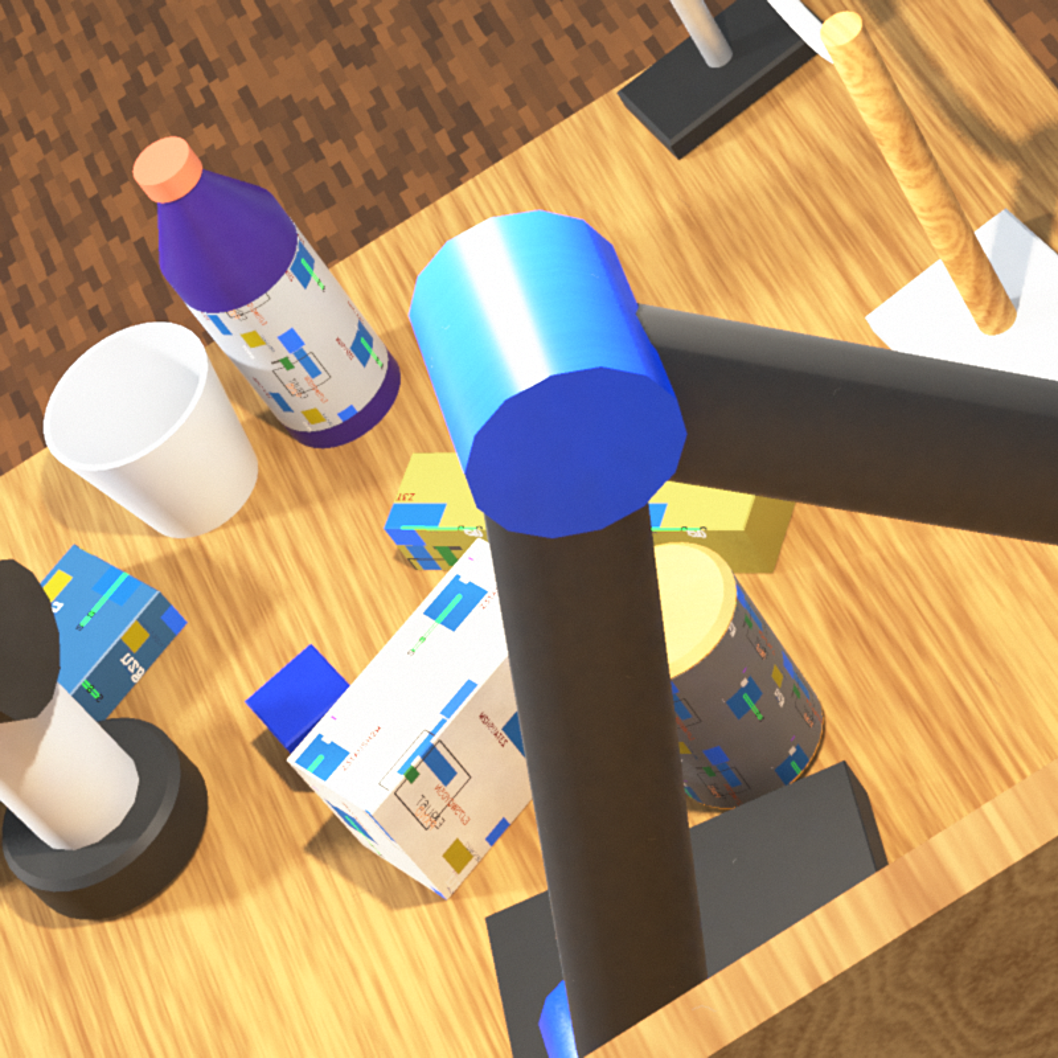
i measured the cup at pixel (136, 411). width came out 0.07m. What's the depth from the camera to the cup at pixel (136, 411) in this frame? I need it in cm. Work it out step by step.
Physical size ~ 7.0 cm, as given
Edge pixels: (79, 474), (228, 399)
Apparent size = sqrt((228 - 79)**2 + (474 - 399)**2) = 167 px
Focal length ~ 3670 px
Distance from the camera = focal length * physical size / apparent size = 3670 * 7.0 / 167 = 153.8 cm
